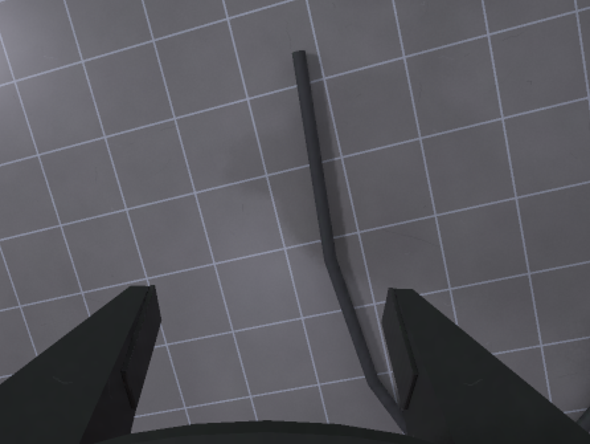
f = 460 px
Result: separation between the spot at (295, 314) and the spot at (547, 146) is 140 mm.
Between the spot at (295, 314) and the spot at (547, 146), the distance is 140 mm.
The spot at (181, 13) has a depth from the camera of 209 mm.
